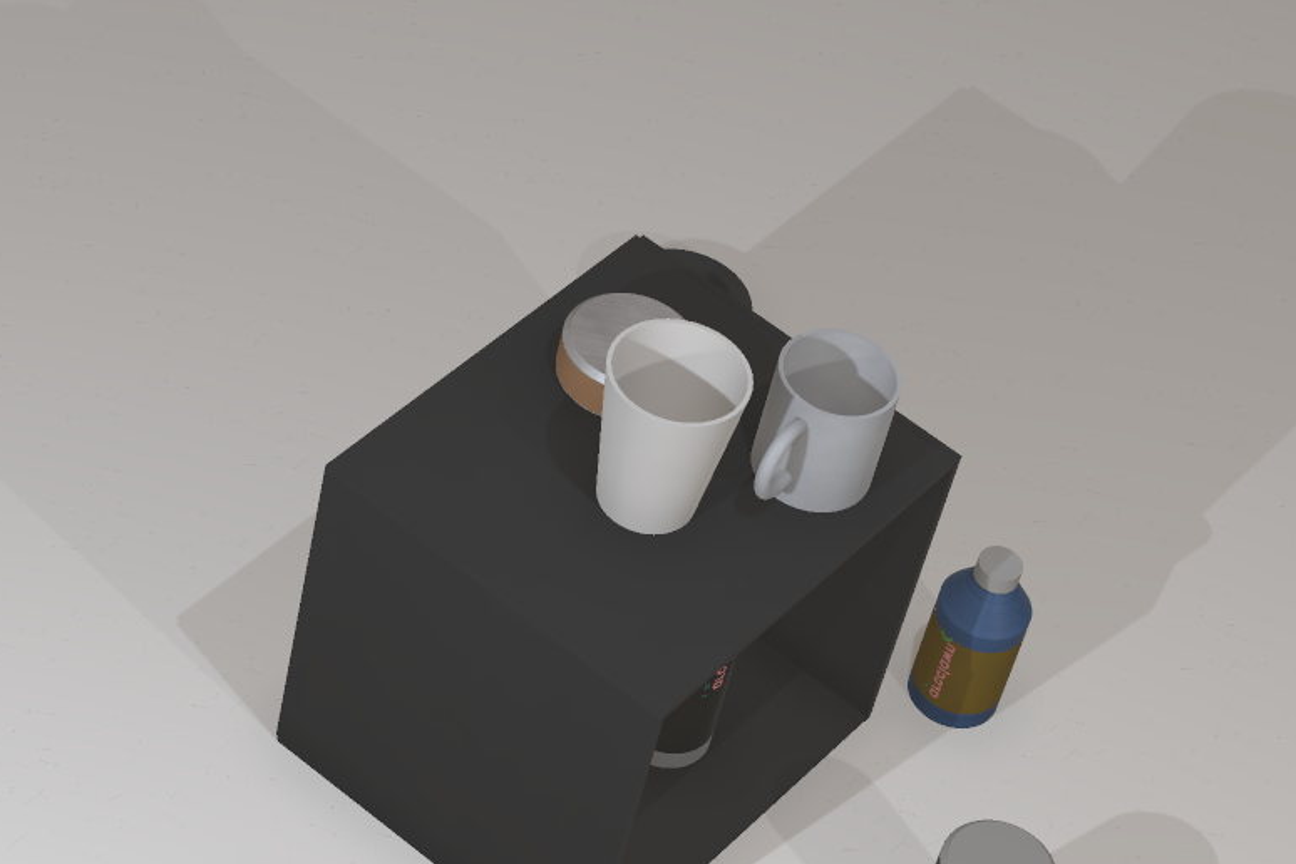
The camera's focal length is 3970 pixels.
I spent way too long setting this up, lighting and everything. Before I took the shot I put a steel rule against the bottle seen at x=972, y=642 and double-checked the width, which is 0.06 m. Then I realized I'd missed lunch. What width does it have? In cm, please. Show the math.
Actual size ≈ 6.0 cm (from the question)
Answer: 6.0 cm
